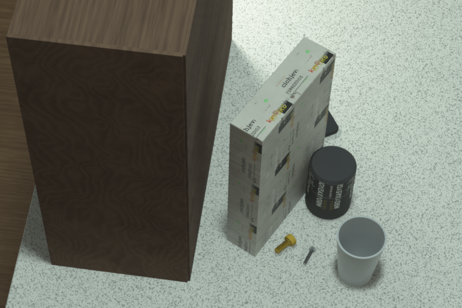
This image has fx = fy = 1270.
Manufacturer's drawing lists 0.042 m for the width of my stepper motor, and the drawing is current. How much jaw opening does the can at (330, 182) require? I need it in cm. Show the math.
Distance from the camera ≈ 198.5 cm
Edge pixels: (307, 179), (353, 185)
Size in pixels = √((353 - 307)² + (185 - 179)²) = 46 px
Actual size = distance from the camera × size in pixels / focal length = 198.5 × 46 / 1270 = 7.2 cm
